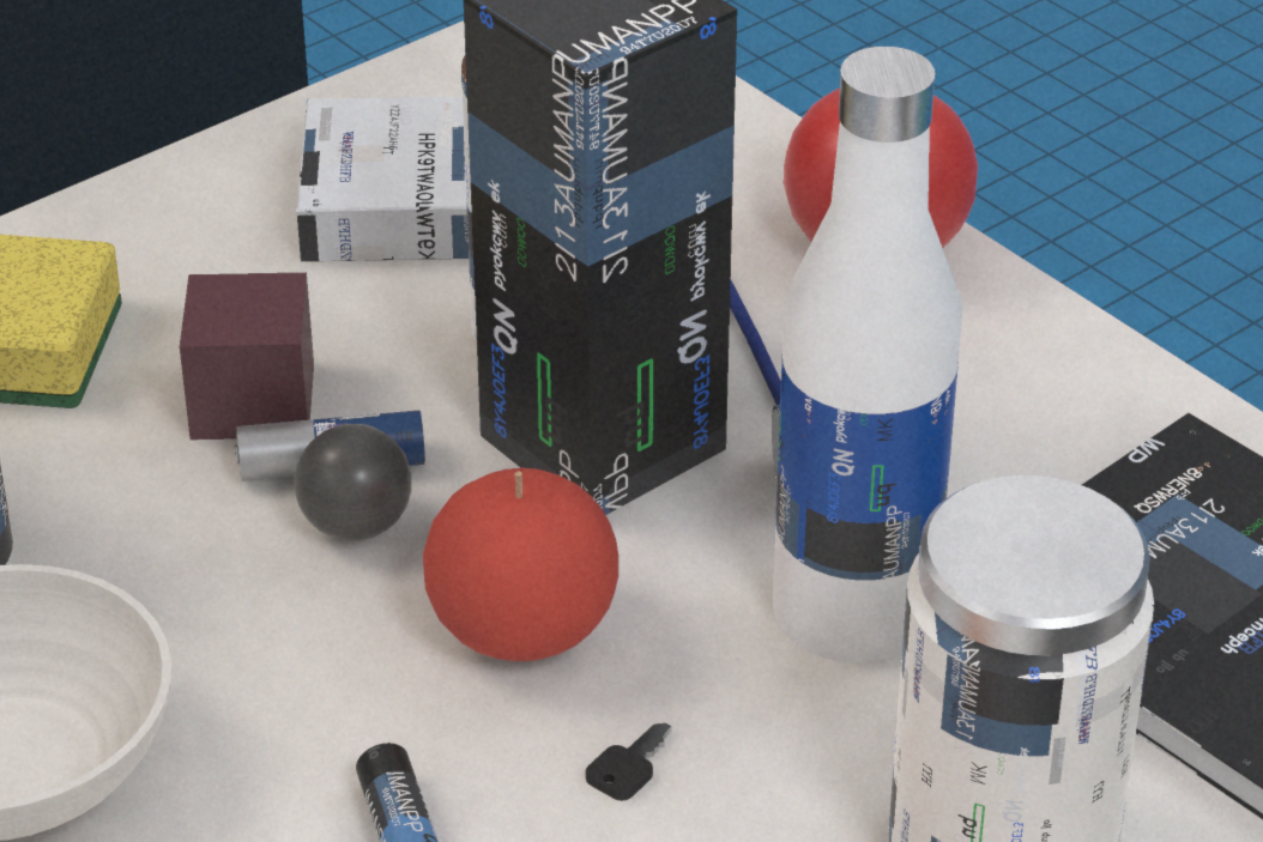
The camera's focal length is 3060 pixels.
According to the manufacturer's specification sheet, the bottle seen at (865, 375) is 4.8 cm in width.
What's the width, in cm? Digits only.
4.8
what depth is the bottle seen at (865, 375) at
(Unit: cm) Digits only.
83
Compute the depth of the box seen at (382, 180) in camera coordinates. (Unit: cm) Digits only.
104.8
